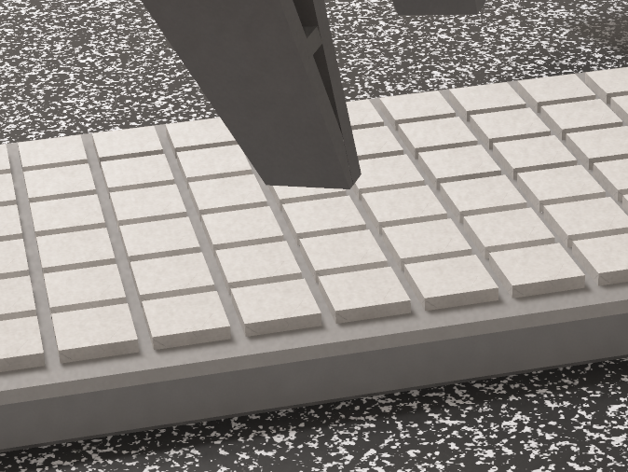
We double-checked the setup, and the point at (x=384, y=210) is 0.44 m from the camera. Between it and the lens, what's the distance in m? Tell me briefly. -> It's 0.44 m, as stated.
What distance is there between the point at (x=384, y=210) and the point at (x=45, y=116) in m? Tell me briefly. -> Straight line: 0.154 m.
